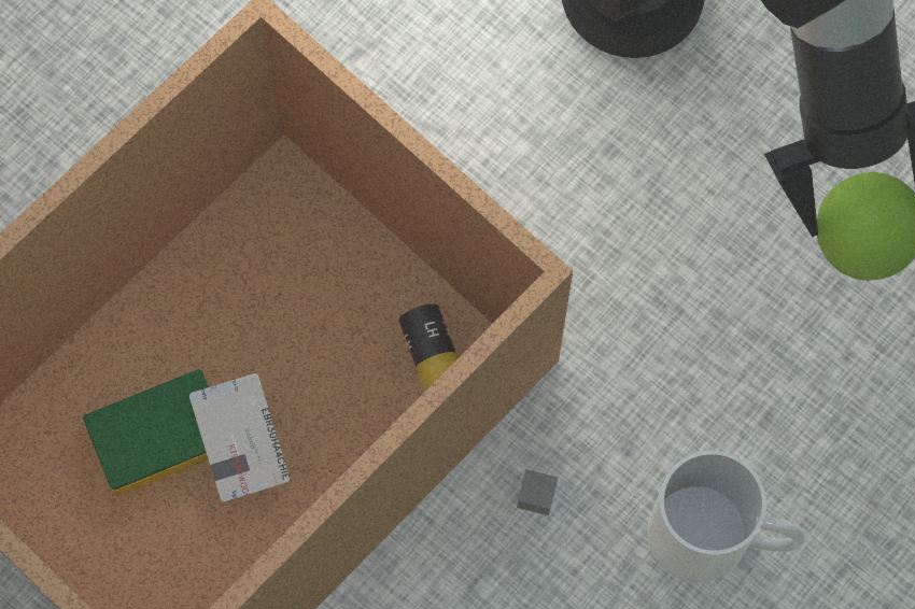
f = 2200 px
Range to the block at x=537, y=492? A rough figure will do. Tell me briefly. 1.7 m from the camera.
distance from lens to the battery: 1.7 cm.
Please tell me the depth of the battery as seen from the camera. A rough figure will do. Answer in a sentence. About 1.7 m, going by the photo. Is 1.7 cm a typo?
